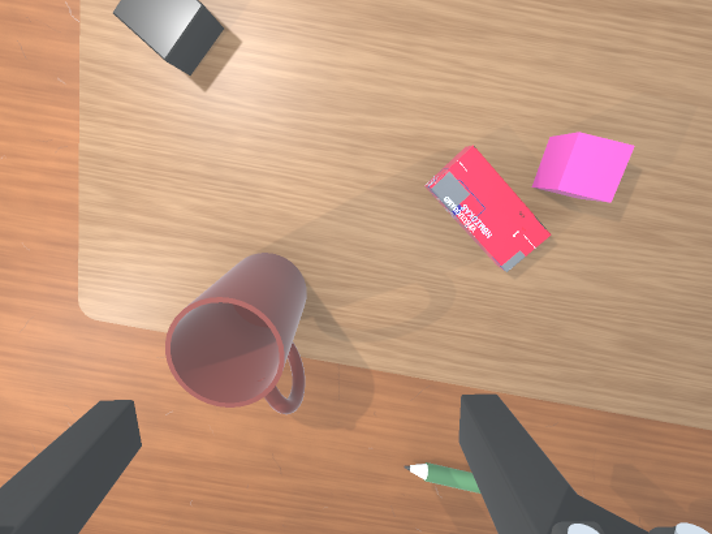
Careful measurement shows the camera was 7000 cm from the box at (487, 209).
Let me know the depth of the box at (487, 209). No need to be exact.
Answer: I think there's been a mix-up: it looks like 29 cm, not 7000 cm.
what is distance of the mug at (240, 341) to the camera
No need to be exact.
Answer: I'd say 29 cm.
